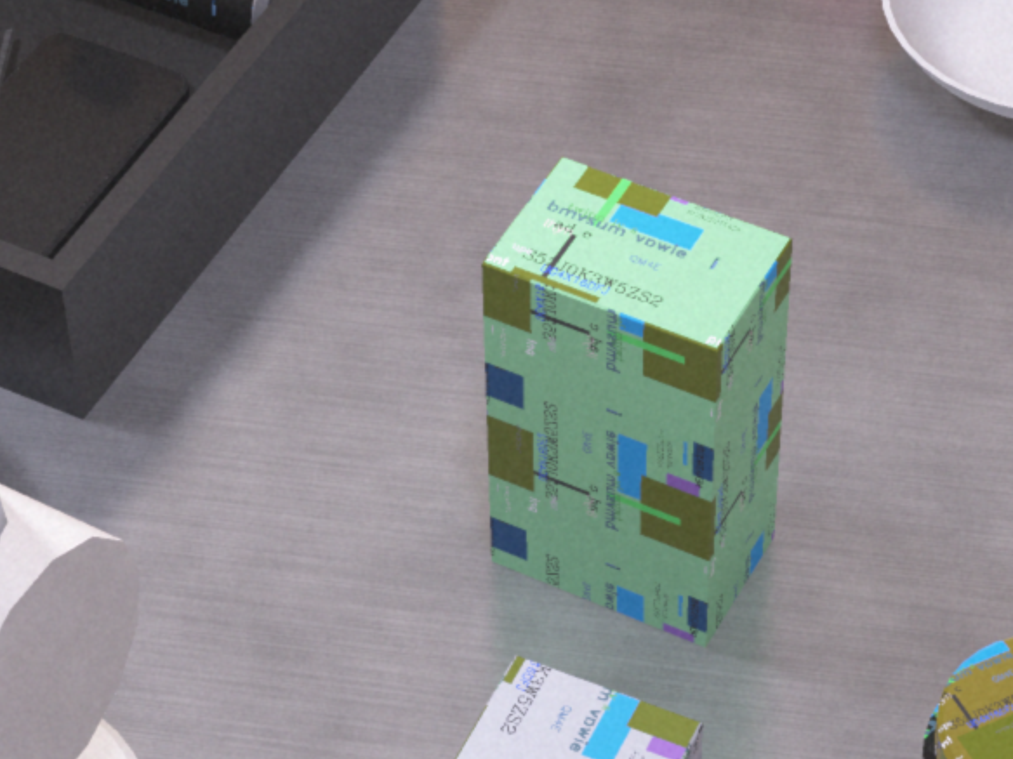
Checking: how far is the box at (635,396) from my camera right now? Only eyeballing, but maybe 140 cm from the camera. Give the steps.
Actual size ≈ 10.8 cm
Endpoints: (488, 393), (781, 411)
Size in pixels = √((781 − 488)² + (411 − 393)²) = 294 px
Focal length ≈ 3380 px
Distance = focal length × actual size / size in pixels = 3380 × 10.8 / 294 = 124.2 cm
